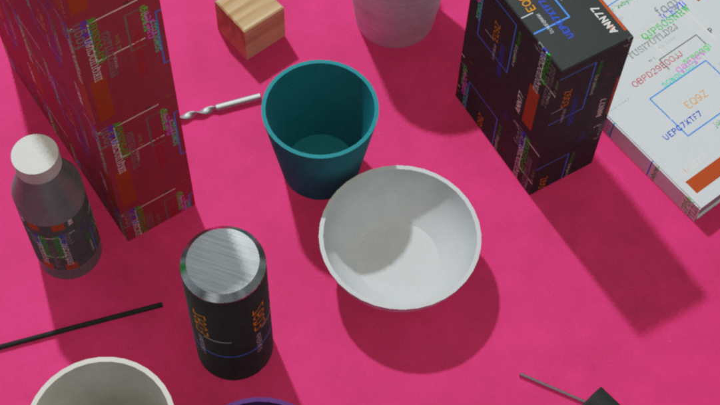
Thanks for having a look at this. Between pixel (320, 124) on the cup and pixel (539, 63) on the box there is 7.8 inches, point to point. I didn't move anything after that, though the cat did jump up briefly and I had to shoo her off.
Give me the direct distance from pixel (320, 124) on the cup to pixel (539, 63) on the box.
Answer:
7.8 inches
